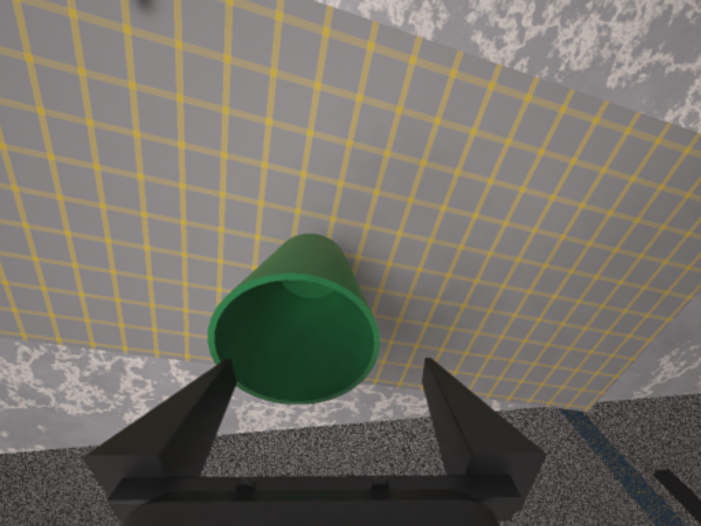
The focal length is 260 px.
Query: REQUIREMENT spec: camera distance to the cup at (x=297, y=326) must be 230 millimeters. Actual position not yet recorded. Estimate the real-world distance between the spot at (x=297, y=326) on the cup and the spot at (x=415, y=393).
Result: 166 millimeters
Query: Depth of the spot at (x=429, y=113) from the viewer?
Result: 160 millimeters from the camera.
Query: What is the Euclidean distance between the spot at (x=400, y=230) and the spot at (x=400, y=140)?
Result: ~61 millimeters
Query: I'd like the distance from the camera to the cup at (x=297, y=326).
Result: The cup at (x=297, y=326) sits about 181 millimeters away.
